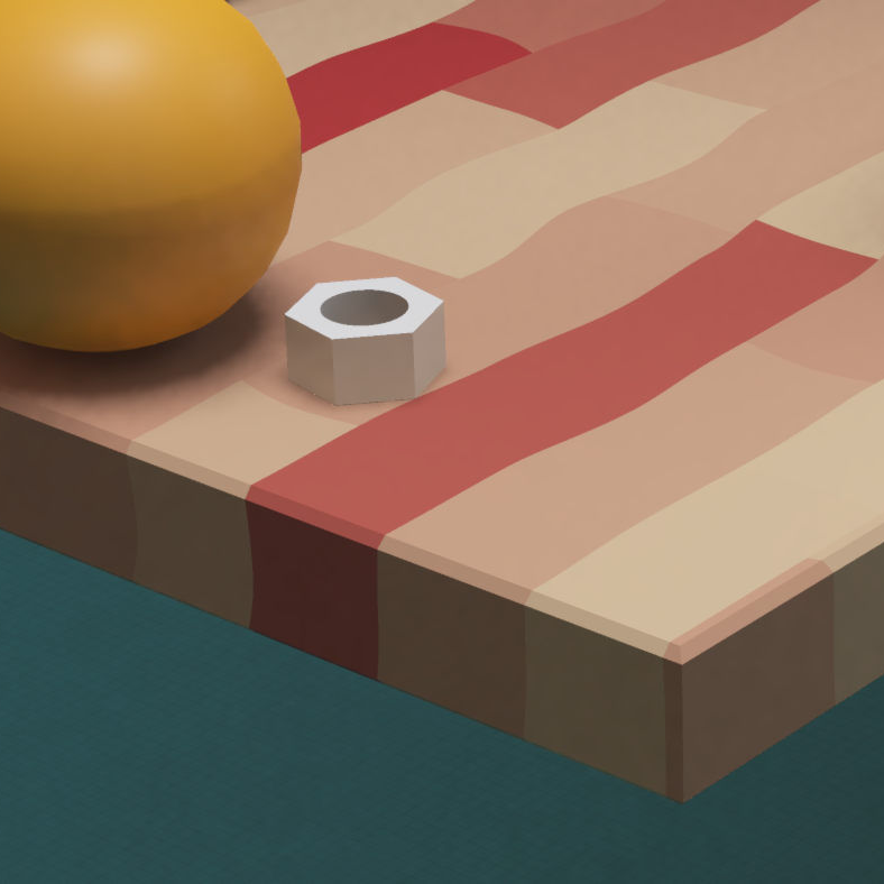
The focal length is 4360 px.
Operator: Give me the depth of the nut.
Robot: Somewhere near 793 mm.
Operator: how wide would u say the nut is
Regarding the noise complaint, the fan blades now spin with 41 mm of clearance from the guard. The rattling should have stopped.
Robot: 29 mm
